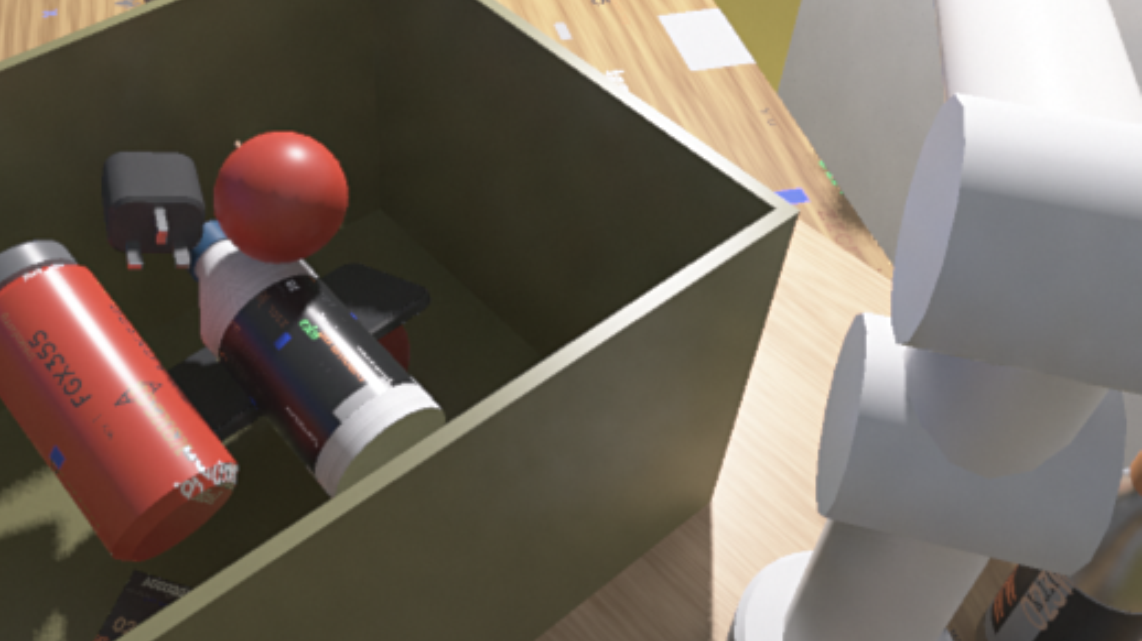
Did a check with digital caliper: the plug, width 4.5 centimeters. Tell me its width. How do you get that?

Actual size = 4.5 cm (given)
There's nothing to calculate: the width is 4.5 cm.
